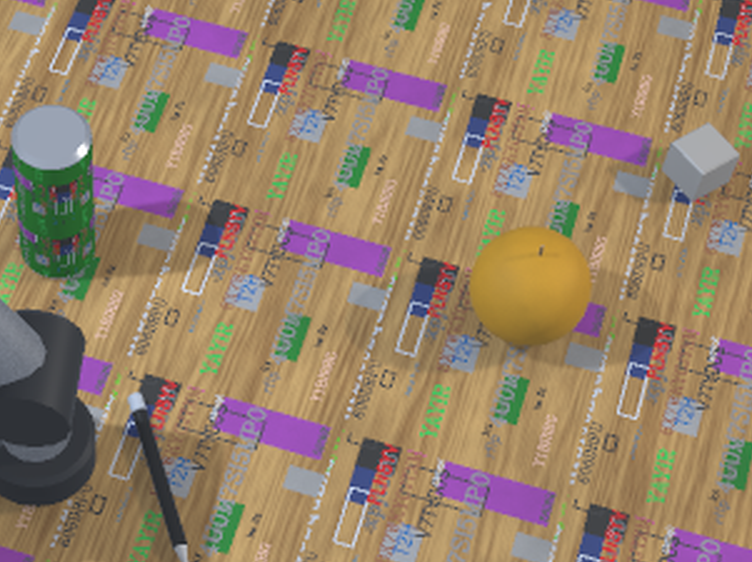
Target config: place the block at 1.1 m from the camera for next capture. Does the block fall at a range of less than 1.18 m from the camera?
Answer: Nope
